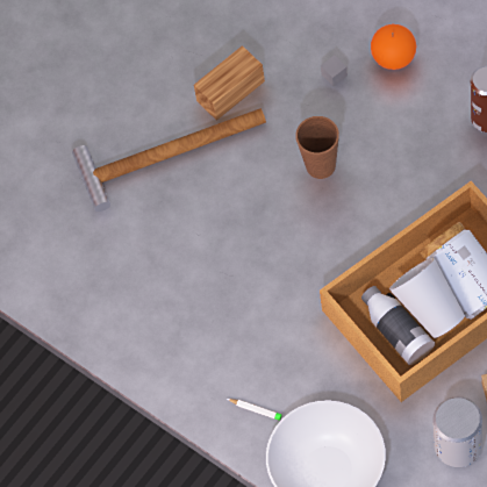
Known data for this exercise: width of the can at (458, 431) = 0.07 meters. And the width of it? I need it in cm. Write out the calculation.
Physical span ≈ 7.0 cm (given)
No estimate is needed, so the answer is 7.0 cm.
